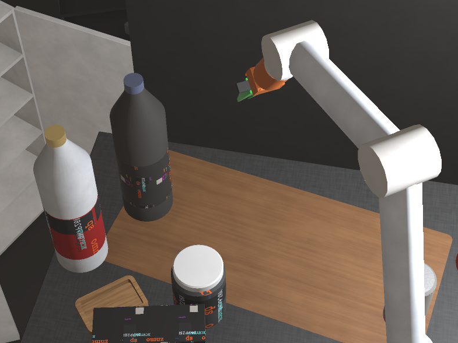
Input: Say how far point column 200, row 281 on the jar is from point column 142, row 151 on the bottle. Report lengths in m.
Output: 0.23 metres.
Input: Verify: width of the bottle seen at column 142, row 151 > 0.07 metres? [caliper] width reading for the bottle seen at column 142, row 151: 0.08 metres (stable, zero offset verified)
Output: Yes.
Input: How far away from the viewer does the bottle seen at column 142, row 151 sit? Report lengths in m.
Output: 1.35 metres.
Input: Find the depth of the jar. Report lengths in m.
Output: 1.28 metres.
